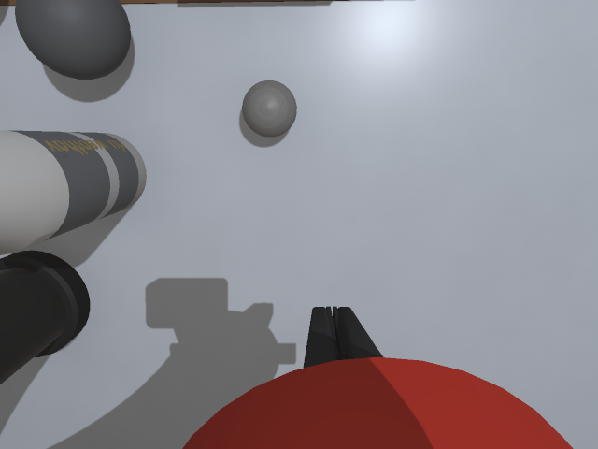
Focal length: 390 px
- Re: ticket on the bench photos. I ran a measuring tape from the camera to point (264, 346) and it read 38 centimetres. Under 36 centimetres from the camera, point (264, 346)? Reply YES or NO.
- NO
